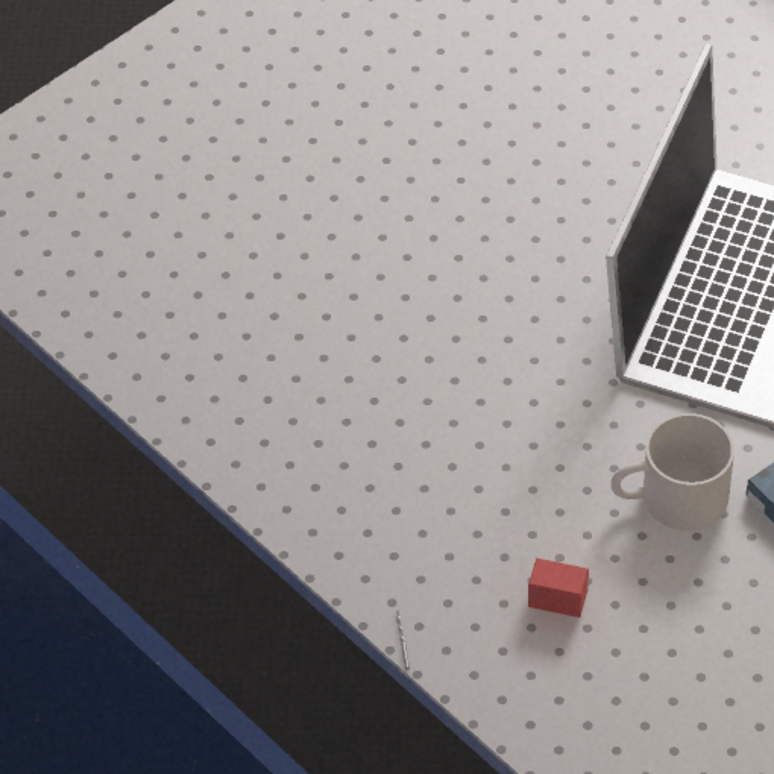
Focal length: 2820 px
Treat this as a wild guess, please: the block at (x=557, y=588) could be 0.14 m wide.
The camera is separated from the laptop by 3.02 m.
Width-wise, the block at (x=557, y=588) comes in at 0.06 m.
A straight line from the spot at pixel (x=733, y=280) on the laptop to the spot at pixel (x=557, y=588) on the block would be 0.46 m long.
